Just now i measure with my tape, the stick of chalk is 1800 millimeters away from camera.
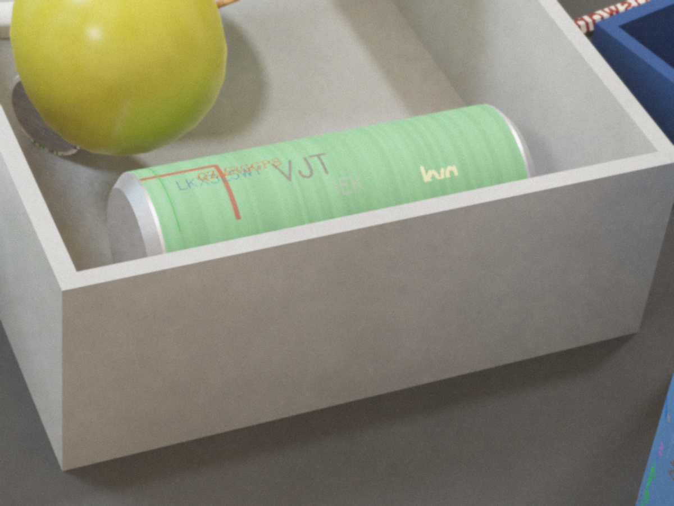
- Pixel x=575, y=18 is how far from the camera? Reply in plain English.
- Depth: 806 millimeters.
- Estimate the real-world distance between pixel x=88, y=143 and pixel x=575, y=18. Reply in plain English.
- Estimated: 243 millimeters.
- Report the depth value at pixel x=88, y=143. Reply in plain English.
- Depth: 648 millimeters.
